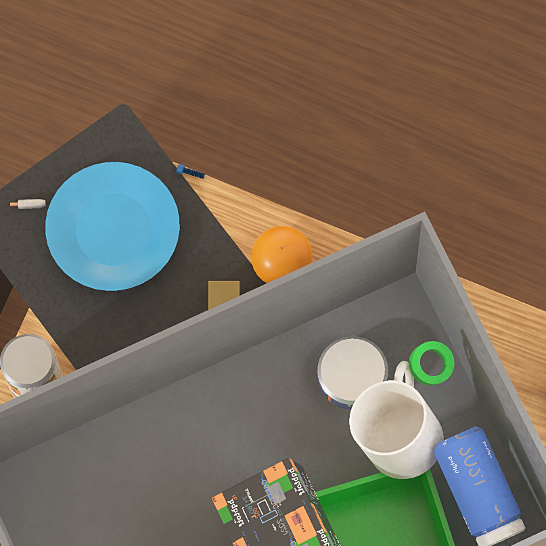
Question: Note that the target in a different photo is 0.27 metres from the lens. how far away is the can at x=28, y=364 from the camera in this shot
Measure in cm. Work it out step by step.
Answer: True size ≈ 6.4 cm
Edge pixels: (3, 373), (52, 350)
Apparent size = sqrt((52 - 3)^2 + (373 - 350)^2) = 54 px
Focal length ≈ 2810 px
Distance from the camera = focal length * true size / apparent size = 2810 * 6.4 / 54 = 333.0 cm
